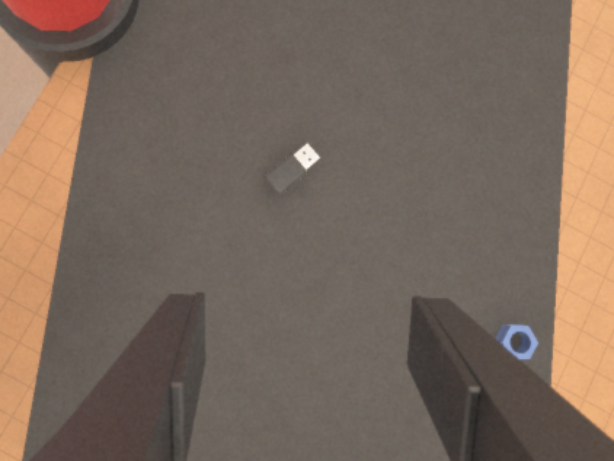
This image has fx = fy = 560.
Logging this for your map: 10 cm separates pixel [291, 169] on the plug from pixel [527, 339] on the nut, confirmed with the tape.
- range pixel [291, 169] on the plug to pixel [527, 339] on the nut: 10 cm.
